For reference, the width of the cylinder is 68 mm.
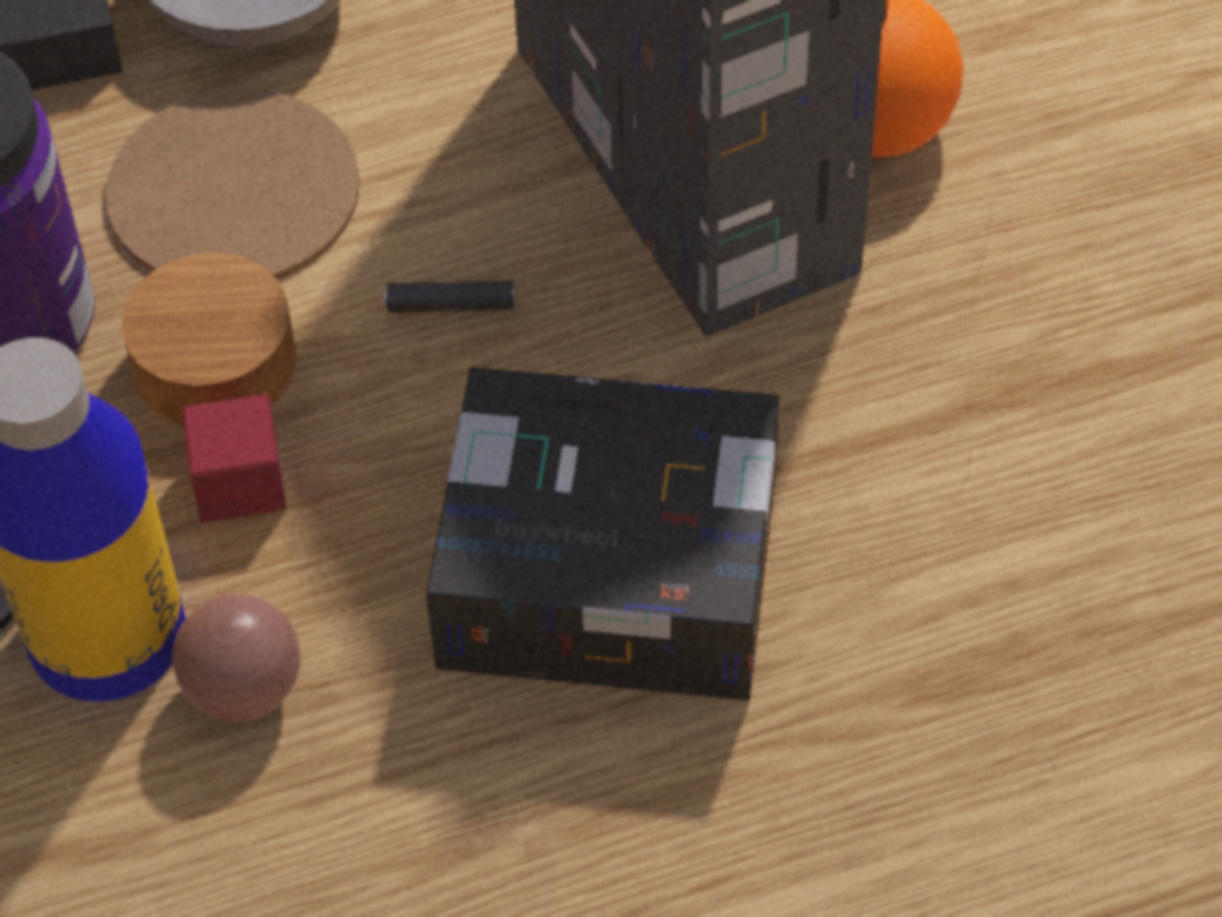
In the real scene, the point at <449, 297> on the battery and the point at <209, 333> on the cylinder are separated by 106 mm, point to point.
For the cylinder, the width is 68 mm.
